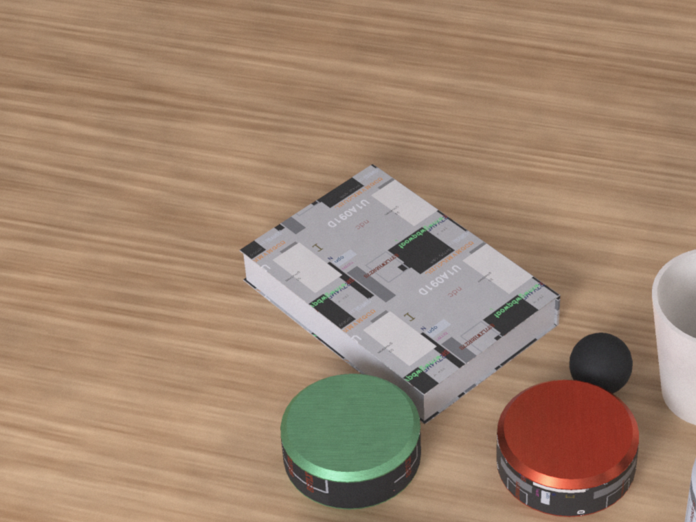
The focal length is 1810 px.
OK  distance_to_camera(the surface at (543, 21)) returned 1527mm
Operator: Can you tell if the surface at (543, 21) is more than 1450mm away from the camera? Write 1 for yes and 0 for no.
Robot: 1
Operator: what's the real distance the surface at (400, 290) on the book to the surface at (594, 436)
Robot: It comes to 187mm.
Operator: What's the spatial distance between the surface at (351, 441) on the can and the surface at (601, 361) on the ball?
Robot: Straight line: 178mm.
